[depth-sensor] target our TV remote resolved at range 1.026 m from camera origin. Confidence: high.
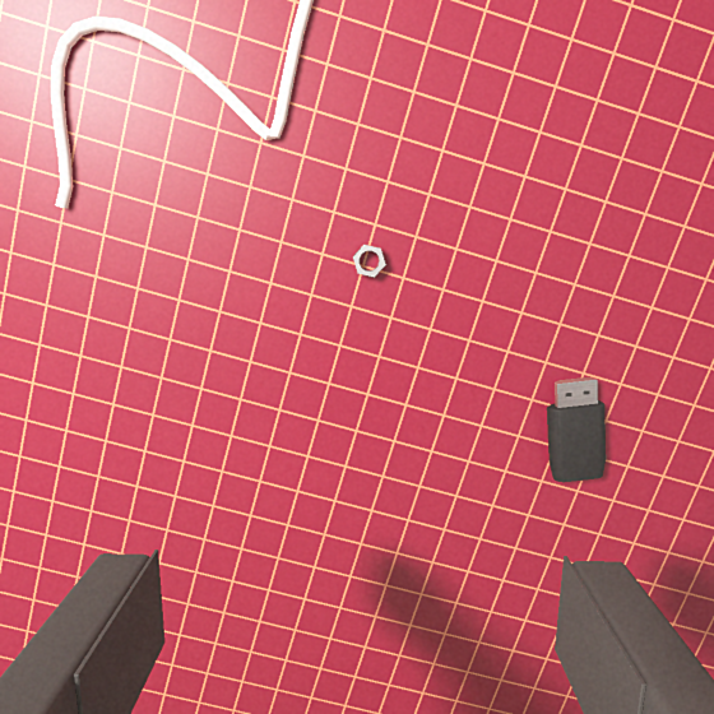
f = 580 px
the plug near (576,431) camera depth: 0.203 m
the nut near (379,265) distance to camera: 0.192 m
